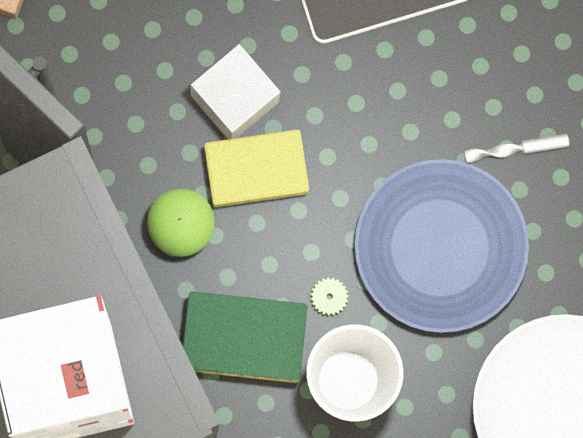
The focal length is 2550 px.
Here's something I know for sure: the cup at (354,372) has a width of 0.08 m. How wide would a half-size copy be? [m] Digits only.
0.04

